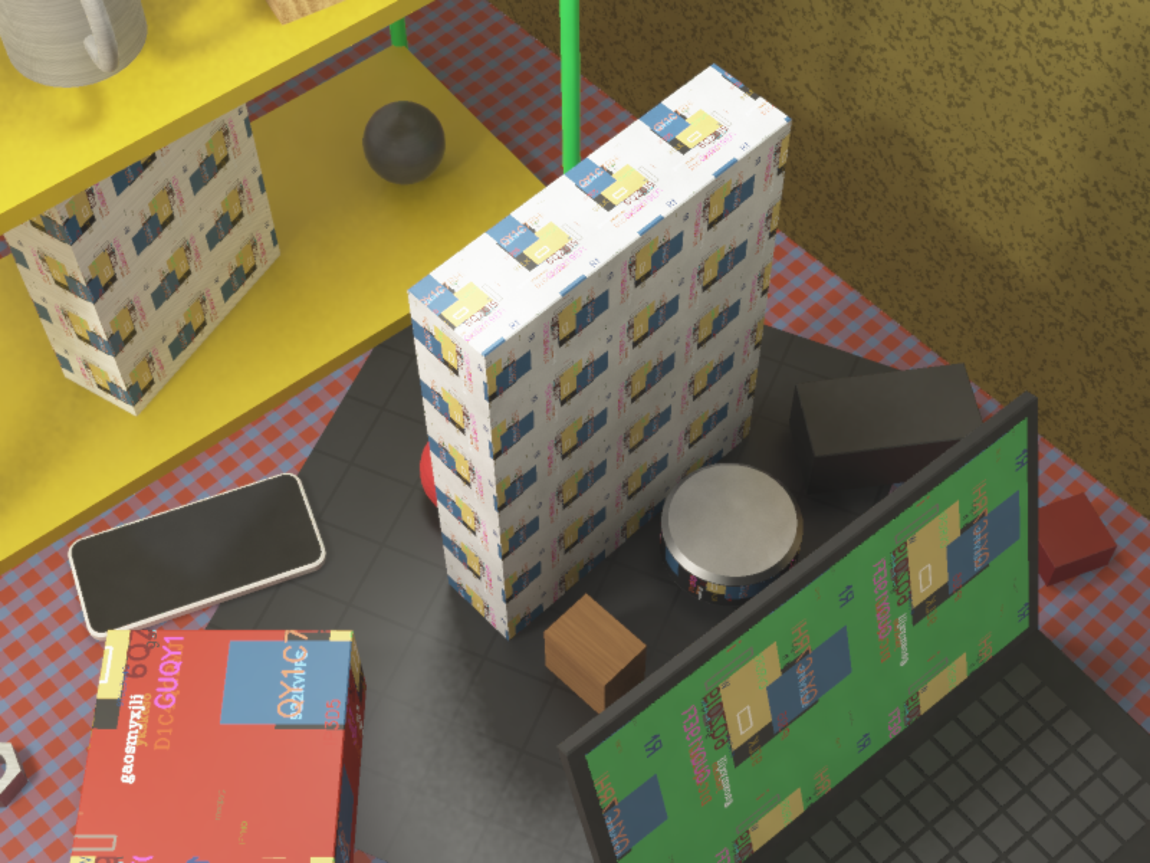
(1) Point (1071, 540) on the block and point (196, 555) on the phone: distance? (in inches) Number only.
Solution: 20.8
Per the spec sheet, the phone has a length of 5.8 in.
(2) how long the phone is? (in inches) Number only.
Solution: 5.8
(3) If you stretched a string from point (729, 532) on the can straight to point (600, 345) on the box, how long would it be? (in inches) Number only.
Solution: 8.3
